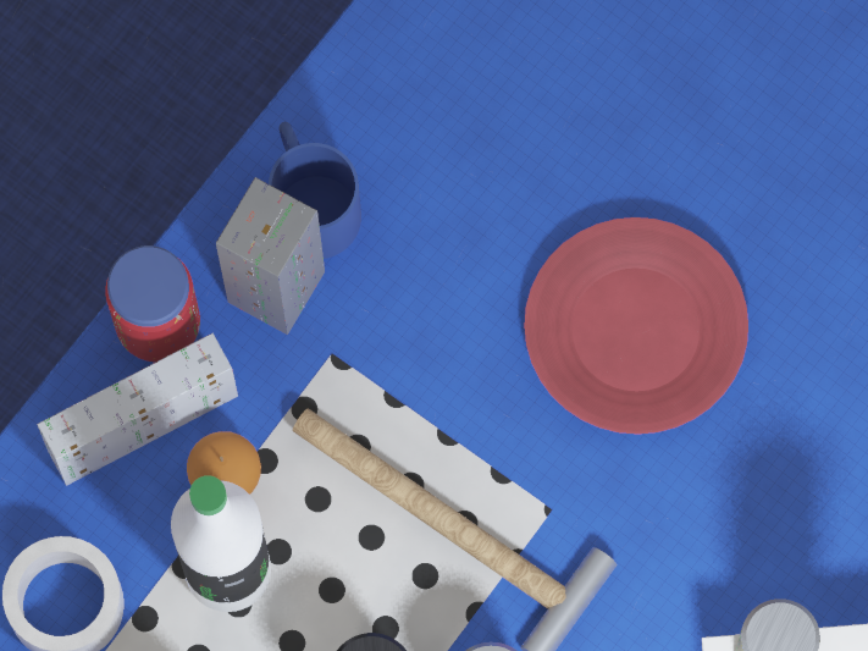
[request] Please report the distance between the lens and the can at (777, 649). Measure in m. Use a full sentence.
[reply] The camera is separated from the can at (777, 649) by 3.69 m.
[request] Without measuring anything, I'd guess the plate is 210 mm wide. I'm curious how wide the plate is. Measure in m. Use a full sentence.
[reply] The true width of the plate is 0.2 m.
